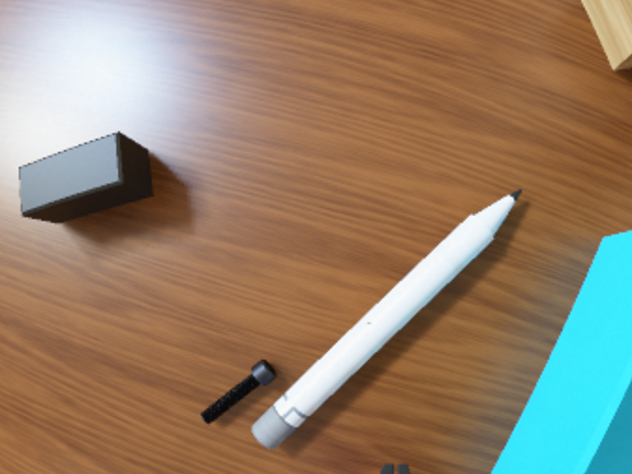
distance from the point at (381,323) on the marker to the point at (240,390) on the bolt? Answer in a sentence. Between the point at (381,323) on the marker and the point at (240,390) on the bolt, the distance is 0.061 meters.
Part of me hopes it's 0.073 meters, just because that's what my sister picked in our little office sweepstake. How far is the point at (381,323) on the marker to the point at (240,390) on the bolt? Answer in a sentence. Between the point at (381,323) on the marker and the point at (240,390) on the bolt, the distance is 0.061 meters.
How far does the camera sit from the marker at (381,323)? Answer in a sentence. The distance between the lens and the marker at (381,323) is 0.186 meters.
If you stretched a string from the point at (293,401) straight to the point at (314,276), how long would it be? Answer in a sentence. The vector from the point at (293,401) to the point at (314,276) has a length of 0.049 meters.
